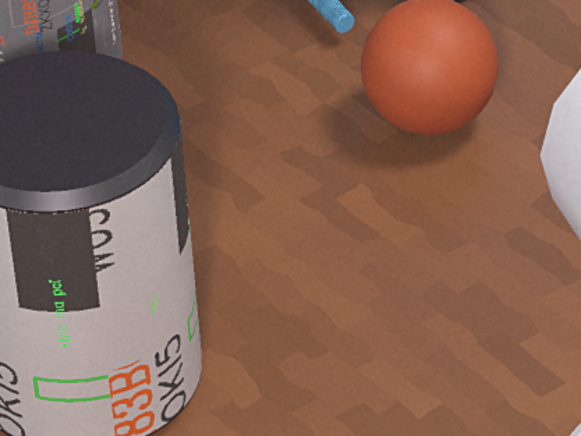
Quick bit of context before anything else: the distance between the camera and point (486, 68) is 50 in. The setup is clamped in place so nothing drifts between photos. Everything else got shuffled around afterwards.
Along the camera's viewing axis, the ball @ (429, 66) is 50 in out.
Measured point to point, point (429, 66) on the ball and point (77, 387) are 8 in apart.
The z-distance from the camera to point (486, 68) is 50 in.
